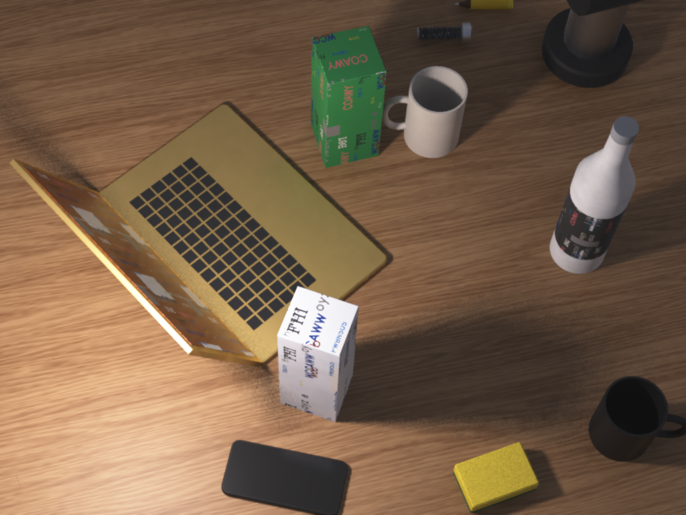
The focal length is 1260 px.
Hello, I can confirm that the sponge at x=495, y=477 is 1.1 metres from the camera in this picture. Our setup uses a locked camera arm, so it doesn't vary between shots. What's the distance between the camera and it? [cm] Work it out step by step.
Distance from the camera = 110.0 cm (given)
There's nothing to calculate: the depth is 110.0 cm.
